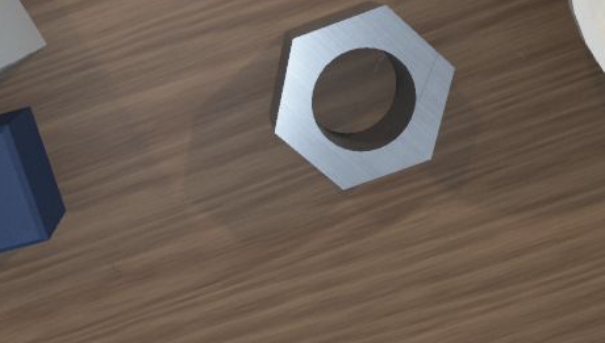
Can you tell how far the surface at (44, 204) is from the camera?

0.181m.

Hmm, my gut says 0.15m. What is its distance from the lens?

0.181m.

